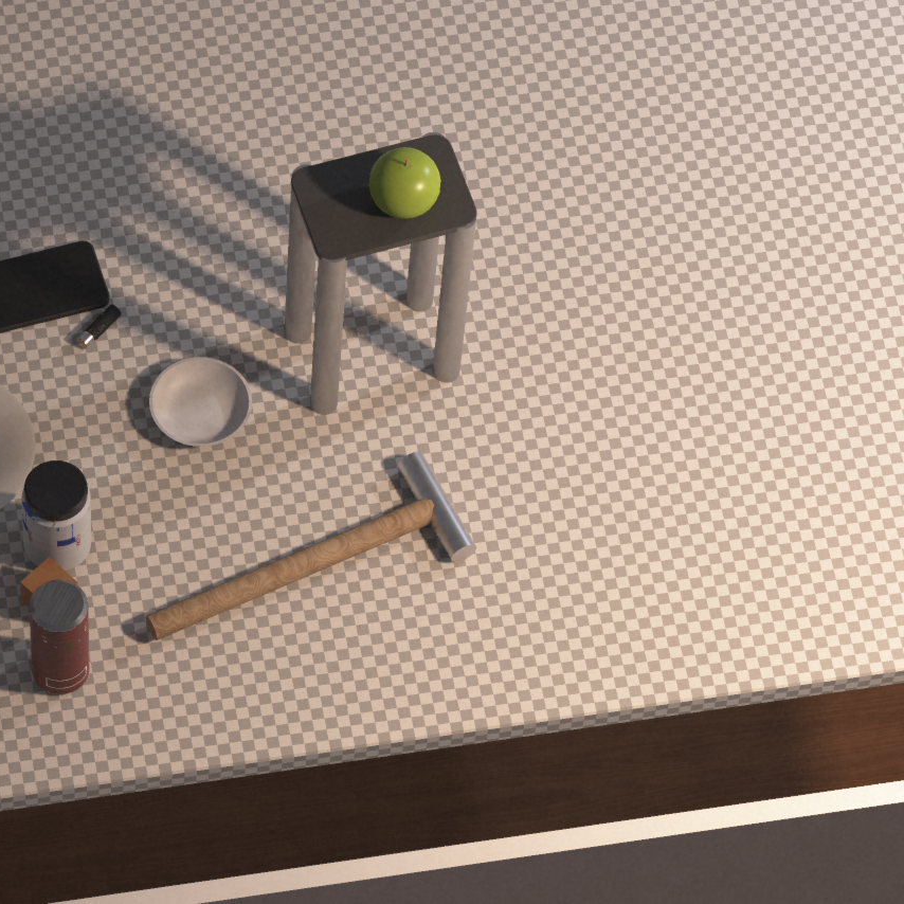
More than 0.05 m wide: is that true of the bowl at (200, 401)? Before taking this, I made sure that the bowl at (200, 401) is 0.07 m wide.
Yes.
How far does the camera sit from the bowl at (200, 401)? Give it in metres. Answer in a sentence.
The depth is 3.59 m.
